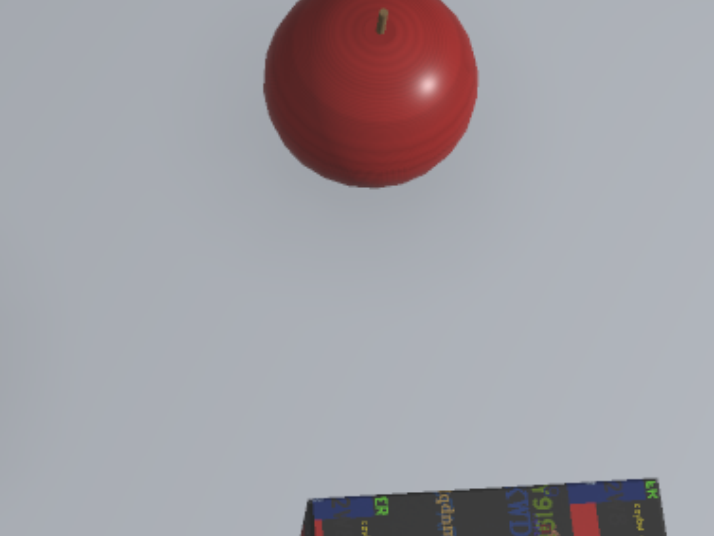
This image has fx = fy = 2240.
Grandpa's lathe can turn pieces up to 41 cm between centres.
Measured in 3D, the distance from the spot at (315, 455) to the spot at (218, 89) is 12.2 cm.
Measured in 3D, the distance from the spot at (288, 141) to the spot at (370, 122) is 3.1 cm.
